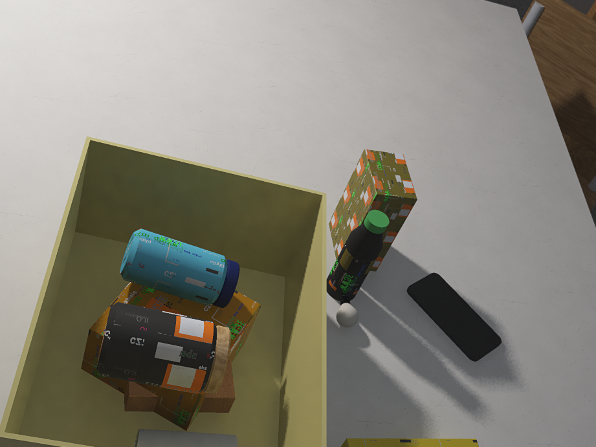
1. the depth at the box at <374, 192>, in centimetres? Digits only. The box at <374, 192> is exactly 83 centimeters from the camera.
83
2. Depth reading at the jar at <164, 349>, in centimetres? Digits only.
63.3
